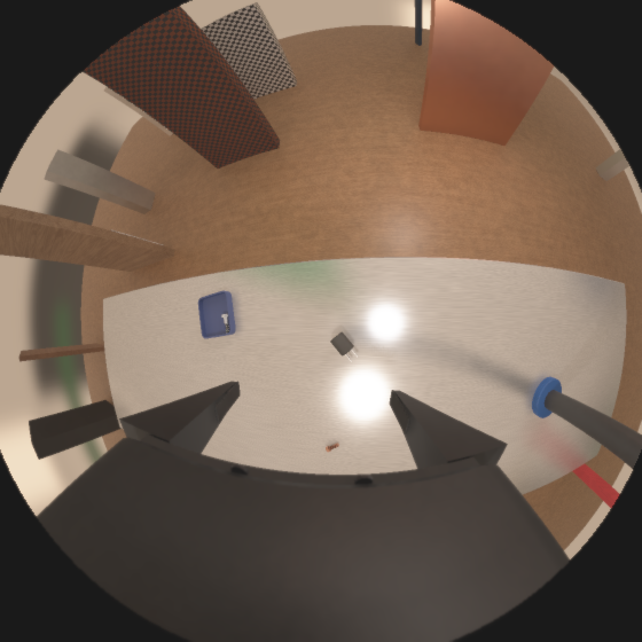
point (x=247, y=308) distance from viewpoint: 404 millimetres
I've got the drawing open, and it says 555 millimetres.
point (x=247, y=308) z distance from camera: 555 millimetres
